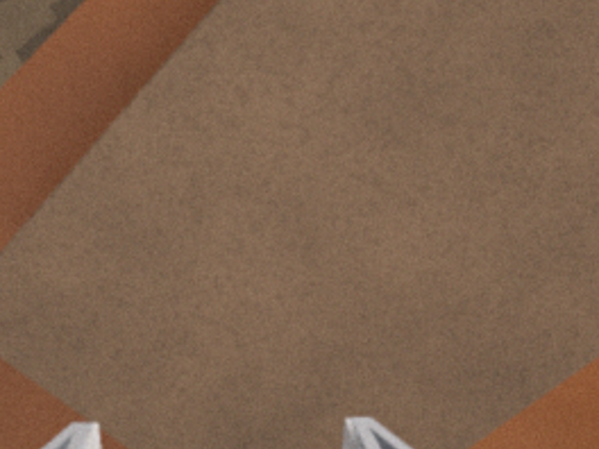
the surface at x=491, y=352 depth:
22 cm
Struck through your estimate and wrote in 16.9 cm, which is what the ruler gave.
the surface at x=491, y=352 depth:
16.9 cm
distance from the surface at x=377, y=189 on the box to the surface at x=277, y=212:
2.6 cm
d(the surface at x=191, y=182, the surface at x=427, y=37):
6.6 cm
